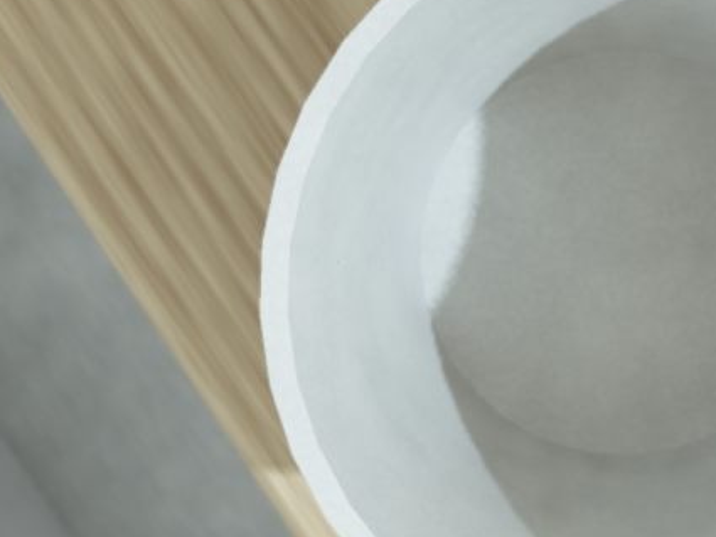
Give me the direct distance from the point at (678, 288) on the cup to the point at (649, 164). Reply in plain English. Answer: Measured in 3D, the distance from the point at (678, 288) on the cup to the point at (649, 164) is 18 millimetres.
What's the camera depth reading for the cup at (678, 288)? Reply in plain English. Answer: The cup at (678, 288) sits 393 millimetres from the camera.
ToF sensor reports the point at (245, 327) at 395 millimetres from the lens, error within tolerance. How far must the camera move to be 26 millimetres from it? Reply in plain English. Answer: Going by the figure you gave, it's 369 millimetres.
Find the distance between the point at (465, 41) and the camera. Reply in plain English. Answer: Seen from the camera, the point at (465, 41) lies at a depth of 335 millimetres.
